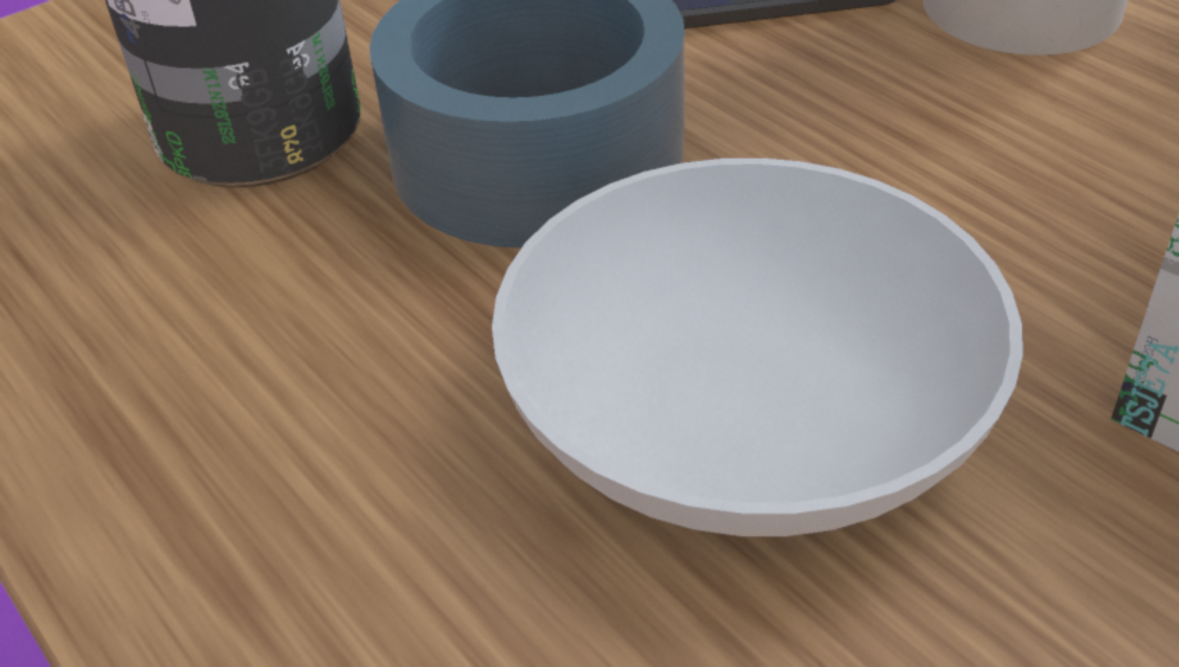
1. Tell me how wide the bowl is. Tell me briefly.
Width-wise, the bowl comes in at 13 cm.
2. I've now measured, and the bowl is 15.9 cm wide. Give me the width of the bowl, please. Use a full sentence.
The physical width of the bowl comes out to 15.9 cm.
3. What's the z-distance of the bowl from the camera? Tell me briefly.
The camera depth at the bowl is 45.1 cm.
